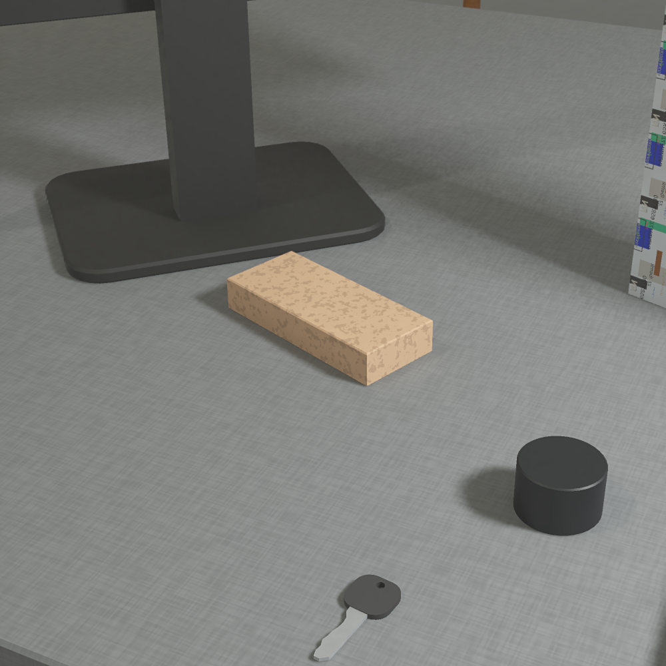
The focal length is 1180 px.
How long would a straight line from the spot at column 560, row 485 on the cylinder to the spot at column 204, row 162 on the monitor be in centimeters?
37.3 centimetres.
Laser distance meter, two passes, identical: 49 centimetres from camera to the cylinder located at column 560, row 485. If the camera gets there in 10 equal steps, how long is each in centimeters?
4.9 centimetres.
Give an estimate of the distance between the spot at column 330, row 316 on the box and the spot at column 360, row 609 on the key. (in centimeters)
19.9 centimetres.
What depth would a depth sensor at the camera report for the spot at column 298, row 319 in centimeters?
62.4 centimetres.
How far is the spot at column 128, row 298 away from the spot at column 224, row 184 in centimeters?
10.8 centimetres.
